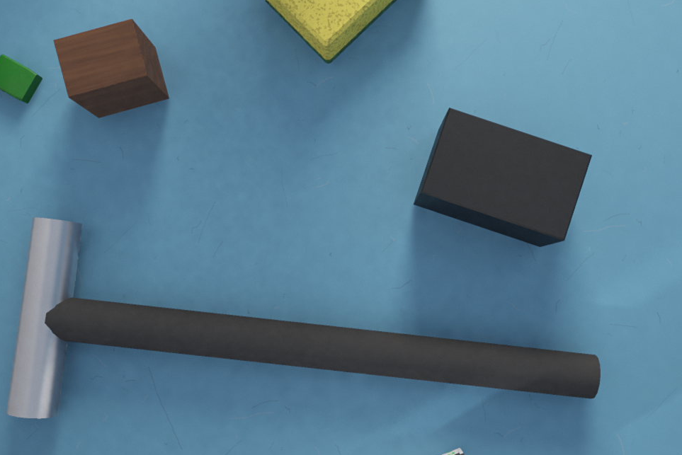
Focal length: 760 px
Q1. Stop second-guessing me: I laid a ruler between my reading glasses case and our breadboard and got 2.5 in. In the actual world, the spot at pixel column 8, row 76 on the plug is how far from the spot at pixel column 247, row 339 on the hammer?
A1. 8 in.

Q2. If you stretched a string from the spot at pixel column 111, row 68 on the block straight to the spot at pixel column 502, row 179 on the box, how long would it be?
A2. 8 in.

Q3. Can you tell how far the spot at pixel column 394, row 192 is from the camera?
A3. 18 in.

